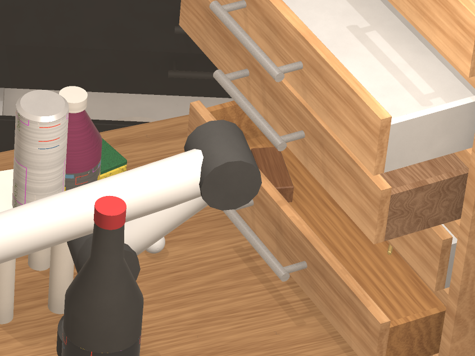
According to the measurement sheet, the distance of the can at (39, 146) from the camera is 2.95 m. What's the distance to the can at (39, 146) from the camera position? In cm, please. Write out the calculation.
Distance from the camera = 295.0 cm (your figure)
There's nothing to calculate: the depth is 295.0 cm.
